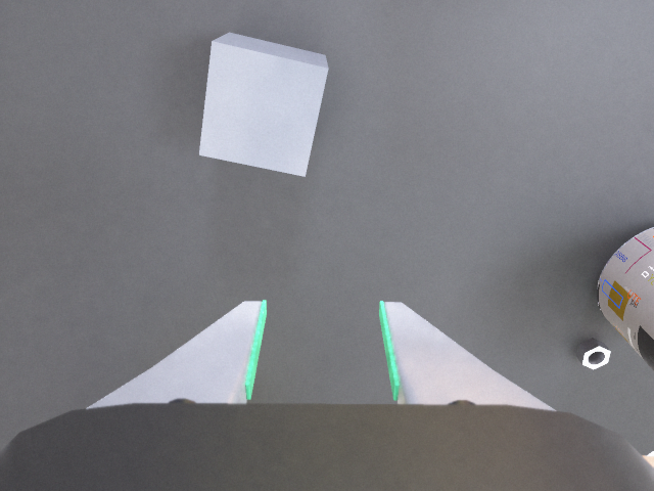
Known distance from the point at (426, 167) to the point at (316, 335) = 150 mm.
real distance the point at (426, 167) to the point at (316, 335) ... 150 mm
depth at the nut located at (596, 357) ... 390 mm
